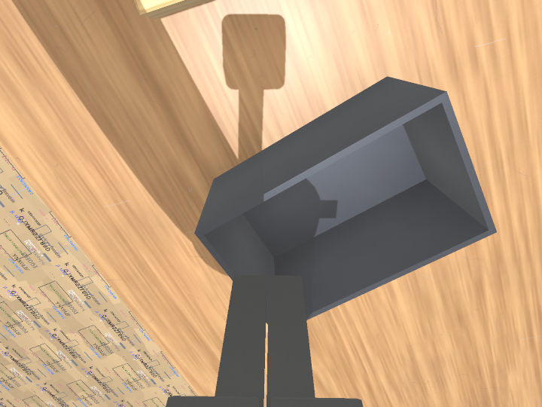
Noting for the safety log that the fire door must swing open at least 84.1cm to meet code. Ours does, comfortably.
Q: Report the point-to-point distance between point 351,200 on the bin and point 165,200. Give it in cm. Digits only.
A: 13.9
